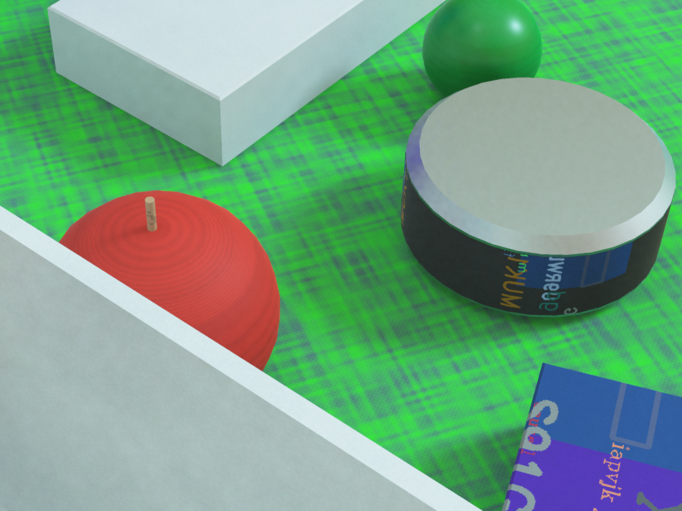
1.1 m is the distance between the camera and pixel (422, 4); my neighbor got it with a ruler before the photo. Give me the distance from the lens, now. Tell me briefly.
The camera depth at pixel (422, 4) is 1.1 m.
